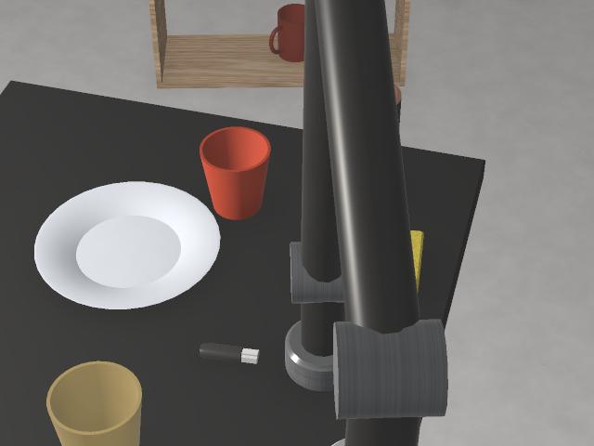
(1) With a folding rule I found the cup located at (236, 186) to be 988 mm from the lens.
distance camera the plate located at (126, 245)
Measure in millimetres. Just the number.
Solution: 994
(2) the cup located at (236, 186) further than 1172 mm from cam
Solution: no
